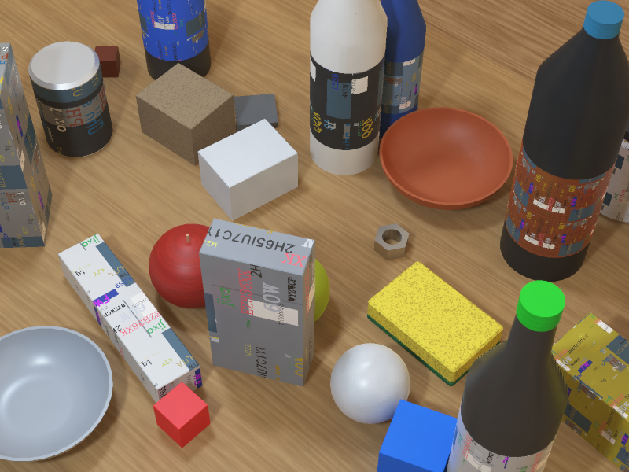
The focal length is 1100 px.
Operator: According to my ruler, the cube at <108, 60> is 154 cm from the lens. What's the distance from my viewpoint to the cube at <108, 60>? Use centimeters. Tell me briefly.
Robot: Seen from the camera, the cube at <108, 60> lies at a depth of 154 cm.
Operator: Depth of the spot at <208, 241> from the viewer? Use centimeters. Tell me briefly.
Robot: The distance between the lens and the spot at <208, 241> is 111 cm.
